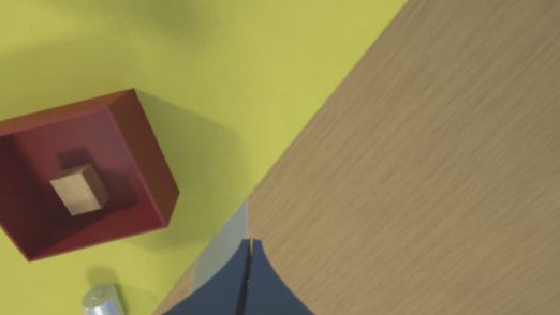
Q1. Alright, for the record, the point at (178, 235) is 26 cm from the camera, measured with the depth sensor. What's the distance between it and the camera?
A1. 26 cm

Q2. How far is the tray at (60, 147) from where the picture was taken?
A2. 21.2 cm

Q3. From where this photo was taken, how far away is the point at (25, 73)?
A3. 19.1 cm

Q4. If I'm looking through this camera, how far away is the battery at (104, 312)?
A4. 25.8 cm

